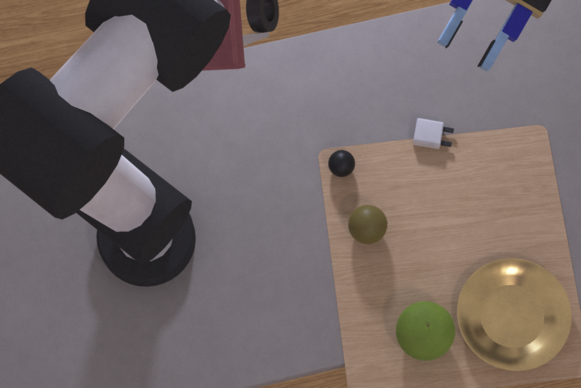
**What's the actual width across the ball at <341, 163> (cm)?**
Around 4 centimeters.

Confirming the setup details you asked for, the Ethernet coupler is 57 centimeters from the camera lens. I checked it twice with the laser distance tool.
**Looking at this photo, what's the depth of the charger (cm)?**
Around 187 centimeters.

